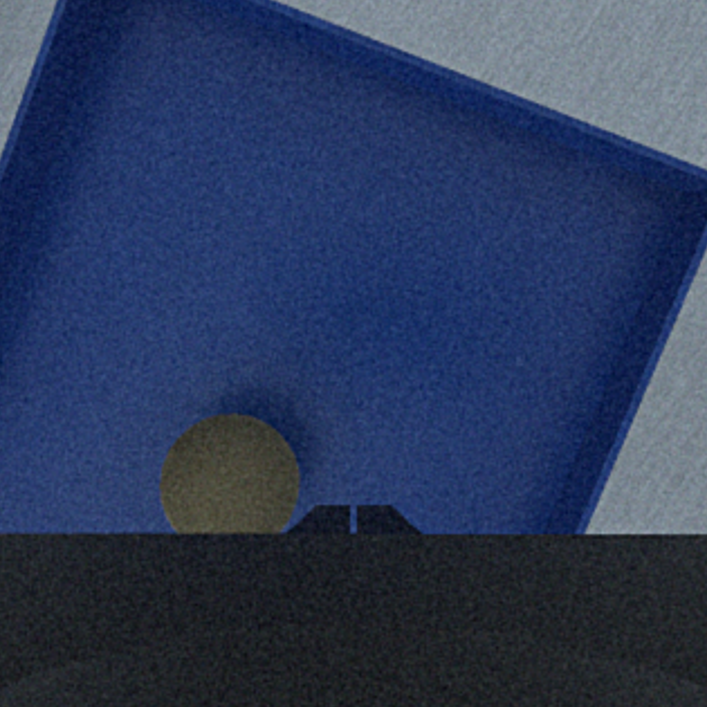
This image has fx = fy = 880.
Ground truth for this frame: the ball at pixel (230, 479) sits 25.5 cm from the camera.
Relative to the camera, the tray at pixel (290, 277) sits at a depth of 28.9 cm.
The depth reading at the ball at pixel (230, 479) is 25.5 cm.
